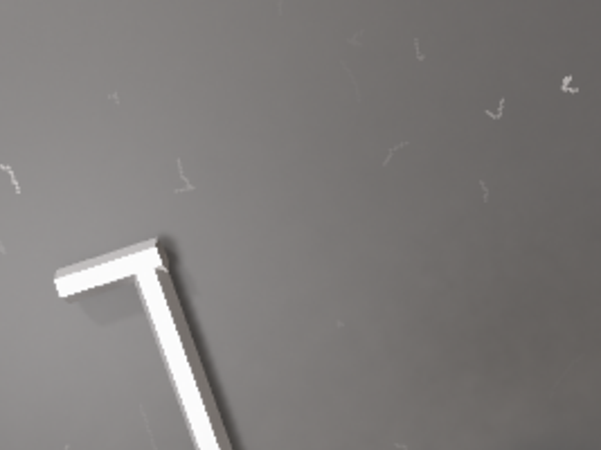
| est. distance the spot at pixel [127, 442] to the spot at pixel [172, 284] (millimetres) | 44 |
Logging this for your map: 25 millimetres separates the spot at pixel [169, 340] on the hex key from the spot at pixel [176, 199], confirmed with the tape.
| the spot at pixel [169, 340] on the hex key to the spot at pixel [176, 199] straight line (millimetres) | 25 |
